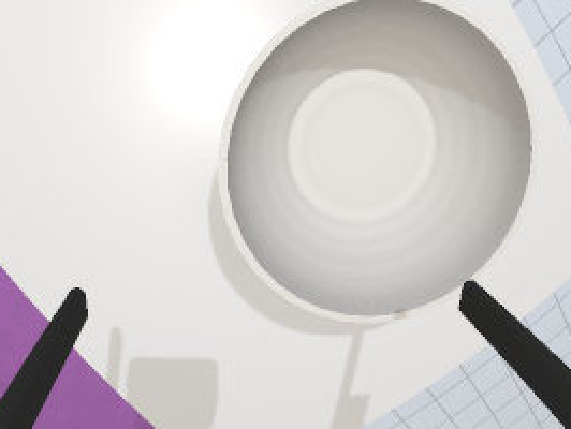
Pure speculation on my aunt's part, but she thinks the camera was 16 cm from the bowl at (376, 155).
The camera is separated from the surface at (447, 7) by 15 cm.
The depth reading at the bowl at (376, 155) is 20 cm.
